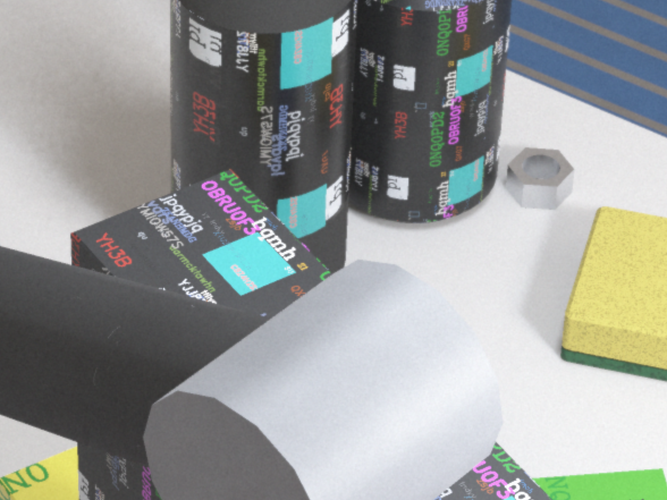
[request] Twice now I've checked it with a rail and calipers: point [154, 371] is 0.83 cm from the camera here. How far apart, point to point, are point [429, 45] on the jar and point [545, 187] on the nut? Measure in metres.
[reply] 0.108m
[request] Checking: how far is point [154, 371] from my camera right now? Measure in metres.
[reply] 0.83 cm can't be right. It looks like about 0.826m.
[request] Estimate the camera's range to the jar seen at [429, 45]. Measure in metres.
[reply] 1.378m
